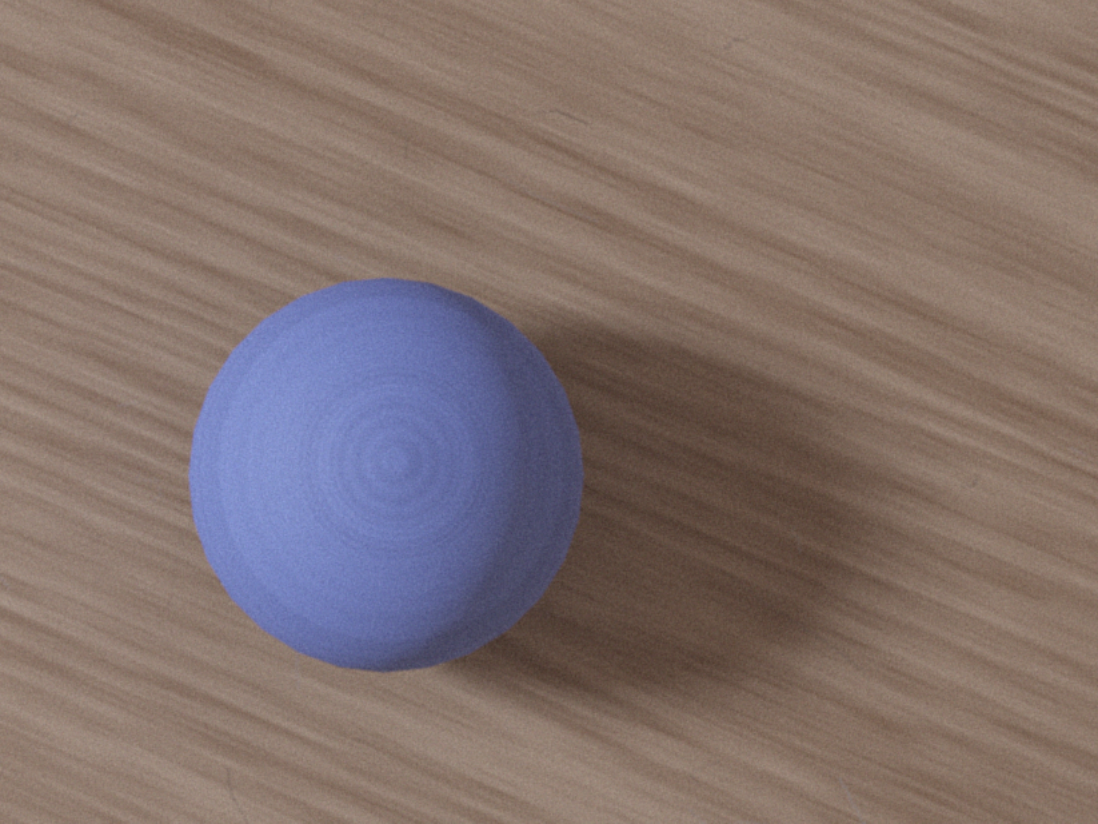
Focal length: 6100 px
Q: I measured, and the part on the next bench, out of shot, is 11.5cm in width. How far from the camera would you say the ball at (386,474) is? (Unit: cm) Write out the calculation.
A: Actual span ≈ 4.8 cm
Edges: (247, 336), (524, 613)
Span in pixels = sqrt((524 - 247)^2 + (613 - 336)^2) = 392 px
Depth = focal length * actual span / span in pixels = 6100 * 4.8 / 392 = 74.7 cm
